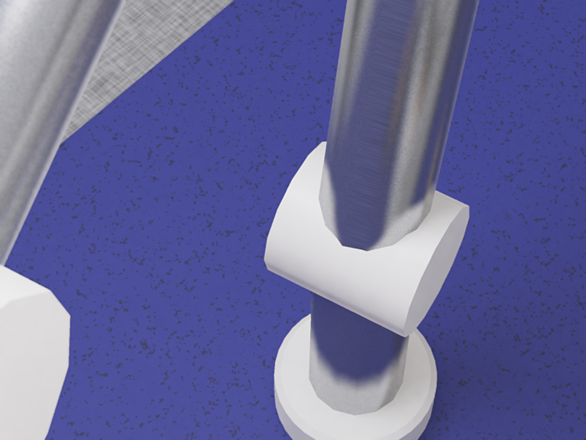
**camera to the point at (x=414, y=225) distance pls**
Approx. 834 mm

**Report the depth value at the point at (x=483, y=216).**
Approx. 1113 mm

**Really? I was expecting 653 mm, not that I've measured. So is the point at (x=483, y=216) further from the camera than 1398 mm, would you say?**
Nope

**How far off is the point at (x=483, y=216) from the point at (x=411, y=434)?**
Approx. 176 mm

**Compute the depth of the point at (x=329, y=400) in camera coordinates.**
Approx. 998 mm

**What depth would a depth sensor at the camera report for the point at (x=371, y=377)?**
Approx. 960 mm

